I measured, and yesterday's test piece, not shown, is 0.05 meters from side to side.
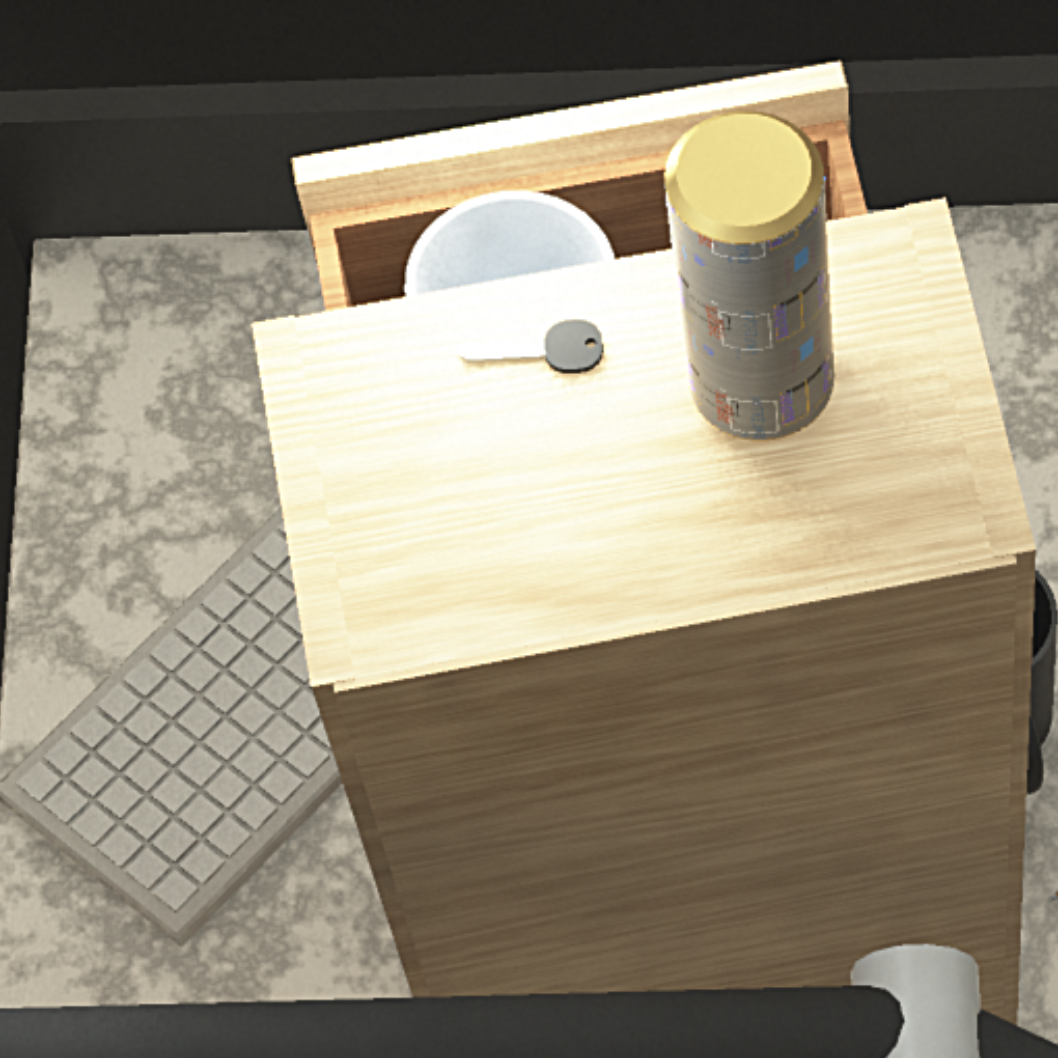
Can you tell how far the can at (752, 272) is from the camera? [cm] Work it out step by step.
True size ~ 5.1 cm
Opposite edges: (677, 283), (827, 268)
Size in the image = sqrt((827 - 677)**2 + (283 - 268)**2) = 151 px
Focal length ~ 3860 px
Depth = focal length * true size / size in the image = 3860 * 5.1 / 151 = 130.4 cm
